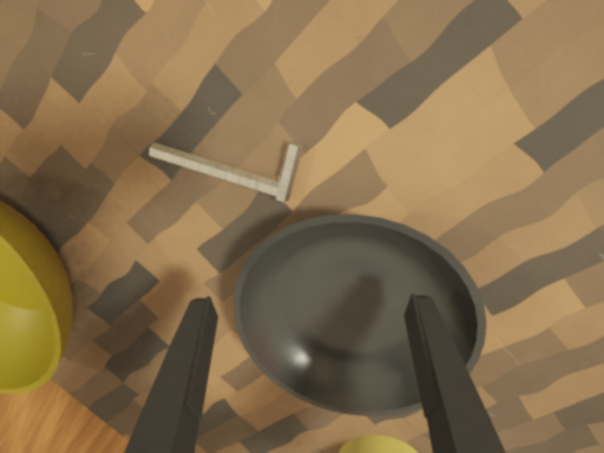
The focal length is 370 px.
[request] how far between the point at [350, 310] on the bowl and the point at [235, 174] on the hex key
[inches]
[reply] 3
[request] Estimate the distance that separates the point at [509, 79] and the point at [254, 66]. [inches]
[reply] 3.3
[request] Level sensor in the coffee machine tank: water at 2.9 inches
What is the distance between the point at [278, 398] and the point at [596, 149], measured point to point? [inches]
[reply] 7.1
